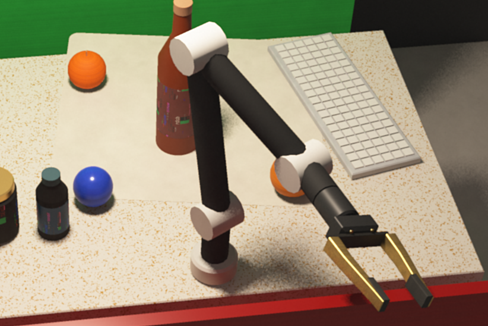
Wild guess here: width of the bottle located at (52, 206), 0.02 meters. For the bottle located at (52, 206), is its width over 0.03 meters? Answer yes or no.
yes
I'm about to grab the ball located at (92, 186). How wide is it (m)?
0.07 meters
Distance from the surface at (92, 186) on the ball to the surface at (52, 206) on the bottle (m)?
0.09 meters
